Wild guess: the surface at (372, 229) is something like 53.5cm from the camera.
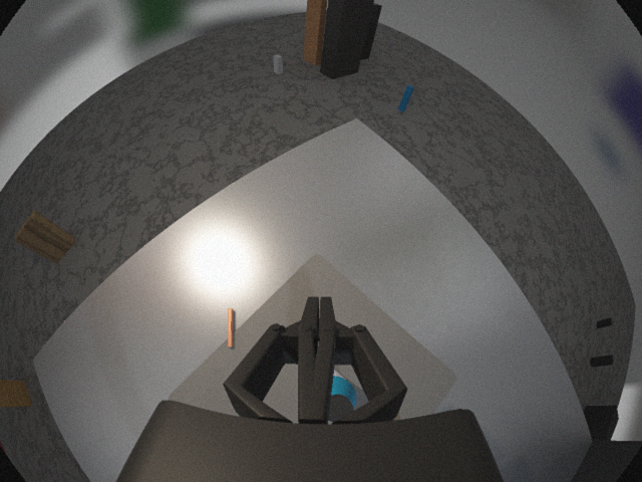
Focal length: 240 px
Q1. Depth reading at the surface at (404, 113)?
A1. The distance from the camera to the surface at (404, 113) is 187.6cm.

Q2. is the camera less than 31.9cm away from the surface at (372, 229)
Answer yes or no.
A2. no

